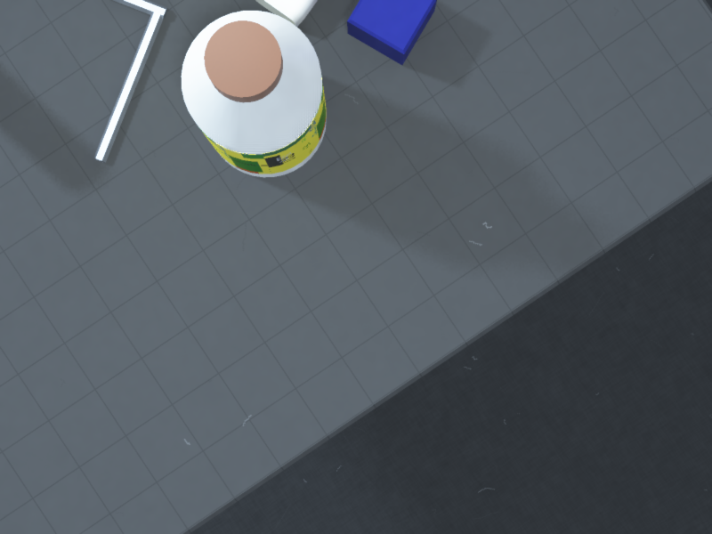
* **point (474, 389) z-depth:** 145 centimeters
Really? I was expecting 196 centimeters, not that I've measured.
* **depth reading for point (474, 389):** 145 centimeters
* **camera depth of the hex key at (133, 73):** 73 centimeters
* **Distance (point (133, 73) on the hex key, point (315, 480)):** 78 centimeters
